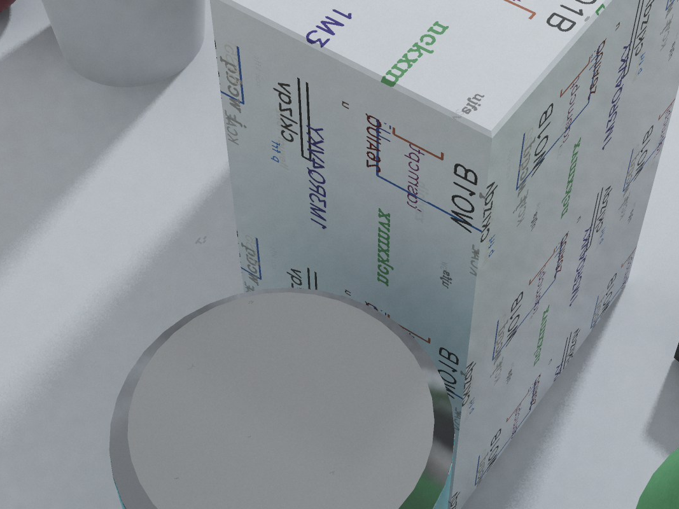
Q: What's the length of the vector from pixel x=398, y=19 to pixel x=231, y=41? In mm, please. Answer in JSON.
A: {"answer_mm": 36}
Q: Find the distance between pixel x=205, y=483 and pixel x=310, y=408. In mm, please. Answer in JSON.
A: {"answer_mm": 25}
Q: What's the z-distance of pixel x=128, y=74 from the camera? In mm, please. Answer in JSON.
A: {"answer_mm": 477}
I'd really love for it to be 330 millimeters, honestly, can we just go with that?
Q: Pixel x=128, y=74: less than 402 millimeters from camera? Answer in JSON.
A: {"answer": false}
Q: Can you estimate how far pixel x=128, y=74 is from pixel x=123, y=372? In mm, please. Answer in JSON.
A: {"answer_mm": 117}
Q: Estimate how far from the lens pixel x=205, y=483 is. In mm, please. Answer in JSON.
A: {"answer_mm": 254}
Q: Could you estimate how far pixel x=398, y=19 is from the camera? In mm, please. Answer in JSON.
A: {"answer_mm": 272}
